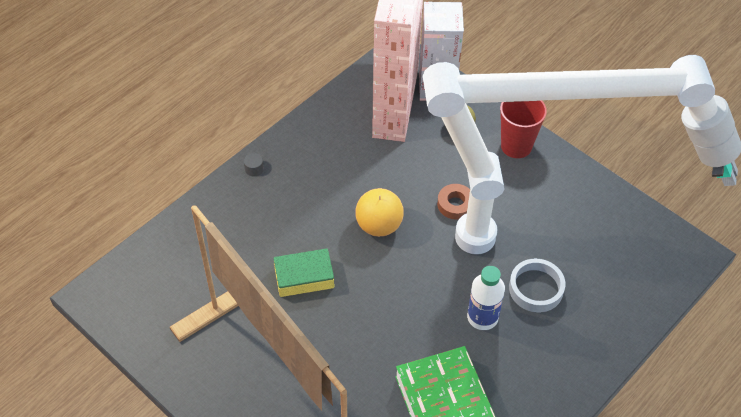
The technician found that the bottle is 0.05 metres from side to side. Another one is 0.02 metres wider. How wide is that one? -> 0.07 metres
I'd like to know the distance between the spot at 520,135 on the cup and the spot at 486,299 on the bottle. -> 0.36 metres
